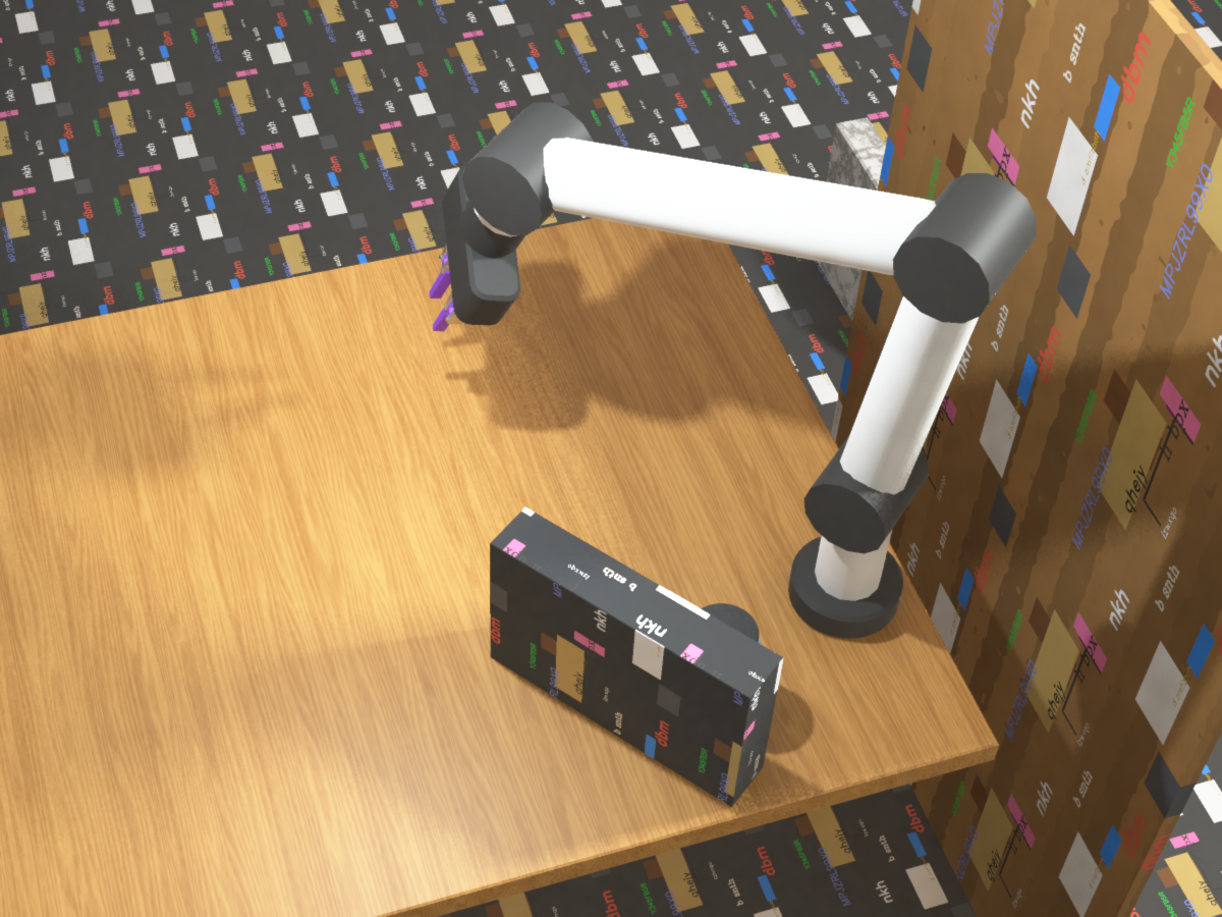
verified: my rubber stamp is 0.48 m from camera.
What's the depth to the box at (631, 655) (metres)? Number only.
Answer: 1.76
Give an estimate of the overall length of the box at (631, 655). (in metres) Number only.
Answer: 0.3
